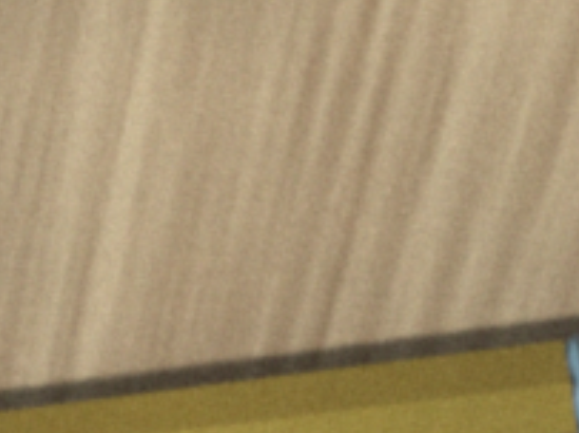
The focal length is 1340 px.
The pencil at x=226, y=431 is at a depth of 4.9 inches.
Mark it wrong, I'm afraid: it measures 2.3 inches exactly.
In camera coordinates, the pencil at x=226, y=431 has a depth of 2.3 inches.
